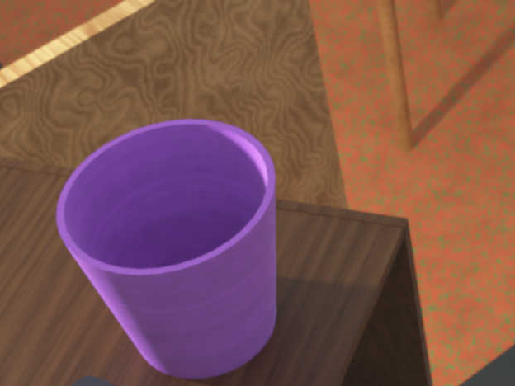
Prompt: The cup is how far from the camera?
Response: About 22.6 inches.

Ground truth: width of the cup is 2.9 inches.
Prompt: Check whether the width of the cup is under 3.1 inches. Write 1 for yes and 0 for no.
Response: 1

